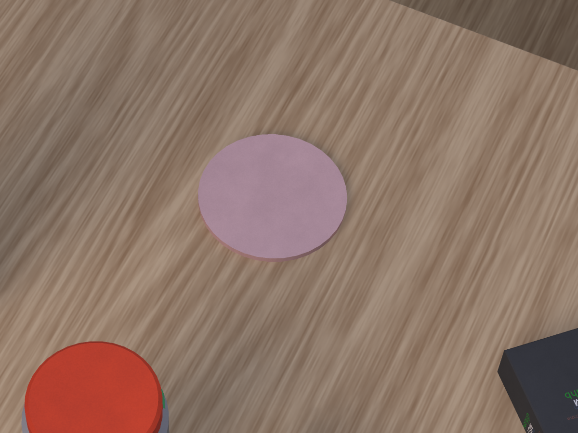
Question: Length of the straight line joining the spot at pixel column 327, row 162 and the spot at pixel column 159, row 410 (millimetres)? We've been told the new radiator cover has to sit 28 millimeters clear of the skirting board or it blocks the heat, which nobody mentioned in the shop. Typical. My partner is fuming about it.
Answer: The distance is about 278 millimeters.

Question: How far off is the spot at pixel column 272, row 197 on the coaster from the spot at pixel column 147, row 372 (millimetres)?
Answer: Roughly 231 millimeters in a straight line.

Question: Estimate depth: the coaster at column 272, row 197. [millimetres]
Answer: It's roughly 1049 millimeters from the lens.

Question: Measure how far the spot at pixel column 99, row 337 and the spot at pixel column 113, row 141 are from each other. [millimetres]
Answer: Roughly 139 millimeters.

